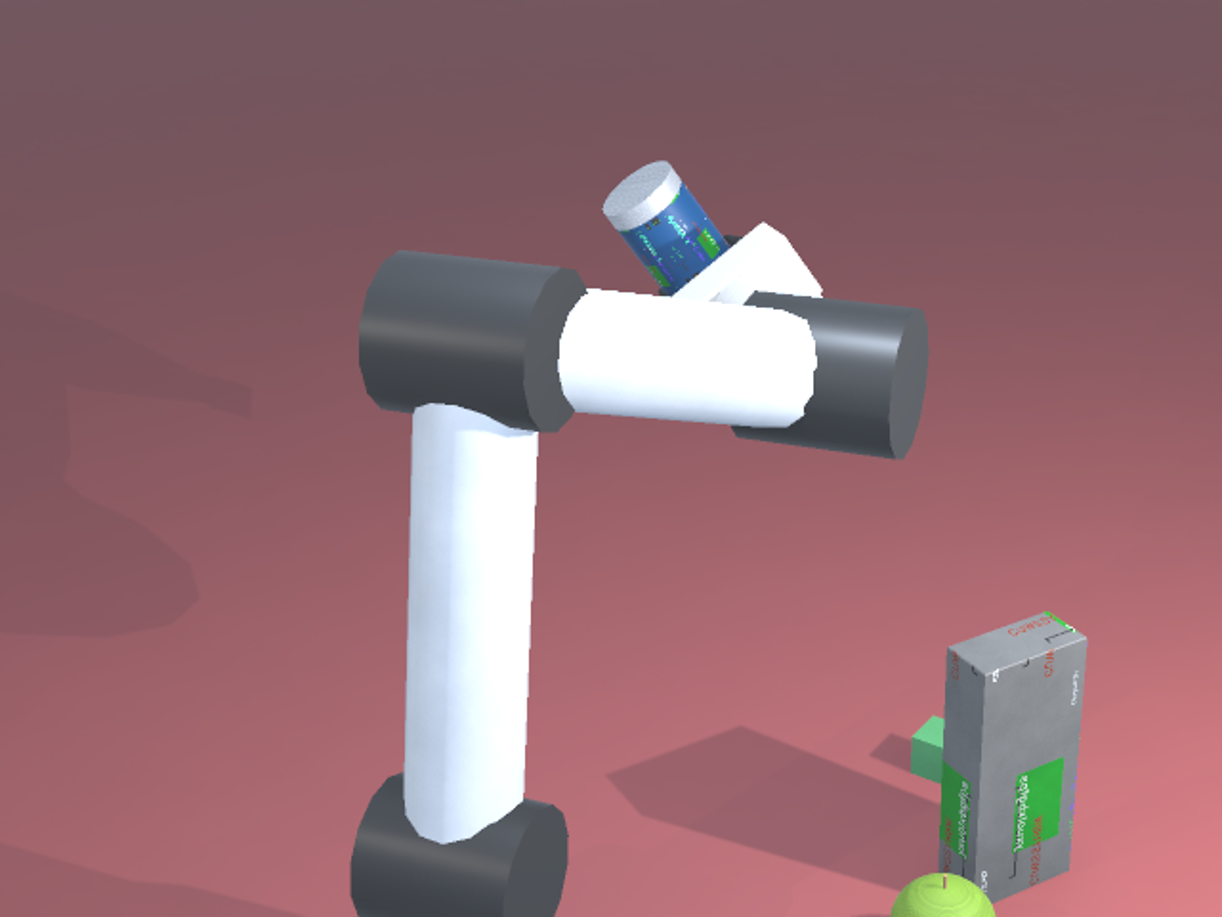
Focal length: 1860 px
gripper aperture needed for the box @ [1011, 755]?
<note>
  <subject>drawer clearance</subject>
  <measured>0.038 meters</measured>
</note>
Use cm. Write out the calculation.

Distance ≈ 126.7 cm
Edge pixels: (943, 751), (1076, 761)
Size in pixels = √((1076 − 943)² + (761 − 751)²) = 133 px
Real size = distance × size in pixels ÷ focal length = 126.7 × 133 ÷ 1860 = 9.1 cm
